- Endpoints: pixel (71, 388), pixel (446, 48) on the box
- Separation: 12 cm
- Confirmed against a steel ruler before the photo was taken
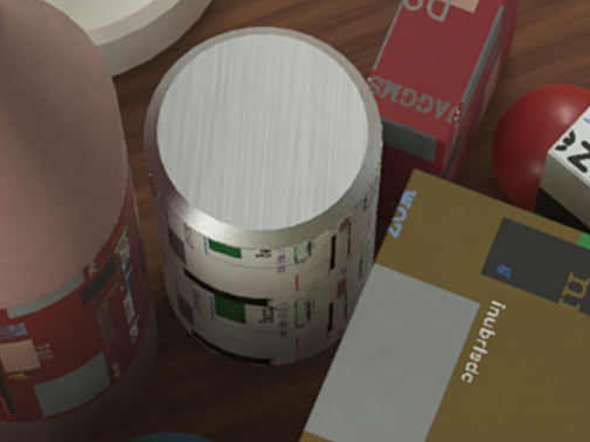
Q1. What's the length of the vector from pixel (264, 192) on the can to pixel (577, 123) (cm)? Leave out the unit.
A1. 7.4

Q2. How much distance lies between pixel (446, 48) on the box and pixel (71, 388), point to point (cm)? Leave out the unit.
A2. 12

